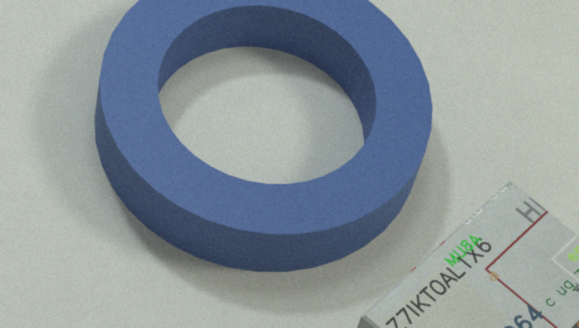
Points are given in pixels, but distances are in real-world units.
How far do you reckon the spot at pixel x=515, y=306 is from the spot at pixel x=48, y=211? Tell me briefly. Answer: Straight line: 196mm.
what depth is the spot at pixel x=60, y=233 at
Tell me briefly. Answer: About 675mm.
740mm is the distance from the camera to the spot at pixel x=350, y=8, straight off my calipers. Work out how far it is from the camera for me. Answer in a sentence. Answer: You said it's 740mm.
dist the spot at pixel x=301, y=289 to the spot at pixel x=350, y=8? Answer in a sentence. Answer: I get 111mm.
